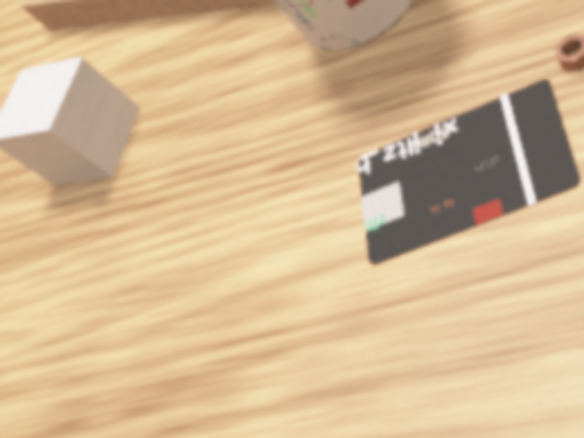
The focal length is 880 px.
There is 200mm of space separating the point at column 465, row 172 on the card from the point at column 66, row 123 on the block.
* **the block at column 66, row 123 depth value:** 429mm
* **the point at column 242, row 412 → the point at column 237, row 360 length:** 22mm
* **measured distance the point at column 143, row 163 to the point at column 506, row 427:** 239mm
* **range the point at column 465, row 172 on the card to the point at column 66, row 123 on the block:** 200mm
